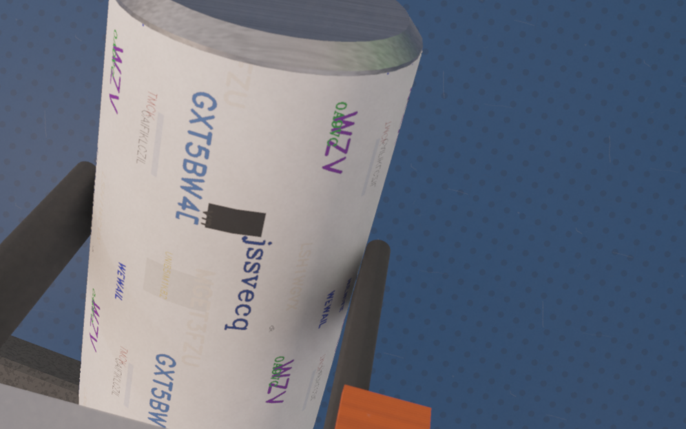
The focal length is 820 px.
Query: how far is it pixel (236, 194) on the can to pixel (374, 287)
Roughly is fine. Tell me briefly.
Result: roughly 4 centimetres
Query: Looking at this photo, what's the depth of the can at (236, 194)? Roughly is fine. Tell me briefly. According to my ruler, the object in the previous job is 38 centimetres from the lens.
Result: 16 centimetres or so.
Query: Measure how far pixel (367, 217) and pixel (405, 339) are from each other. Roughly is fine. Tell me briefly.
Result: Approximately 95 centimetres.
